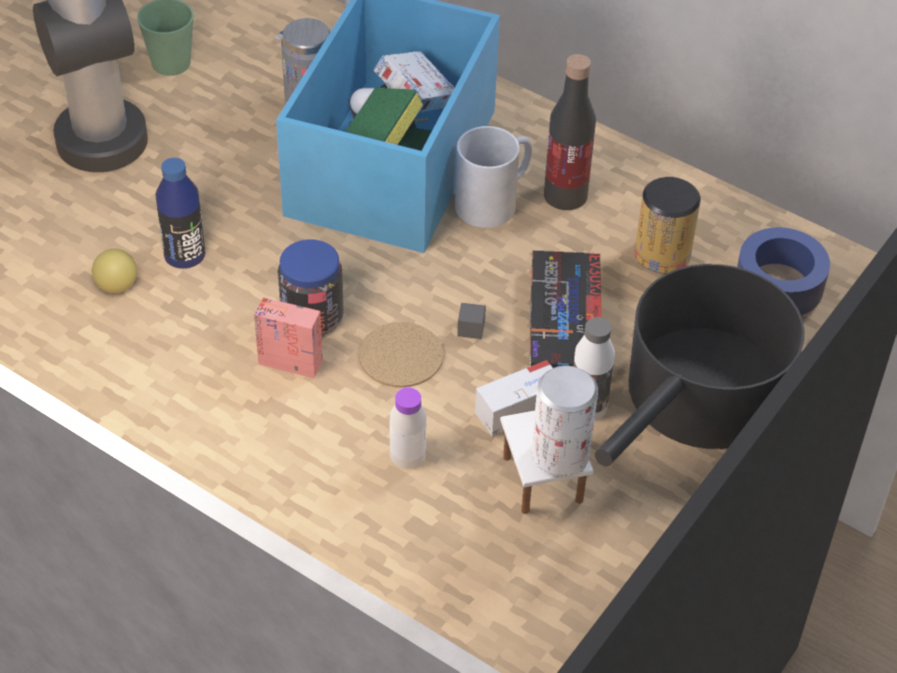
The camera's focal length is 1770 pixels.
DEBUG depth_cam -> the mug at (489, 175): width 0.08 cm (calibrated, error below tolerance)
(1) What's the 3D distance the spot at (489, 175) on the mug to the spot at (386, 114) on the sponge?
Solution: Approximately 0.16 meters.
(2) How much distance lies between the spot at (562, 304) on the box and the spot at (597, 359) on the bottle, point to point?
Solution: Approximately 0.17 meters.
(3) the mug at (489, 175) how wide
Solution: That 0.08 cm doesn't fit this picture. I'd estimate 0.08 meters.
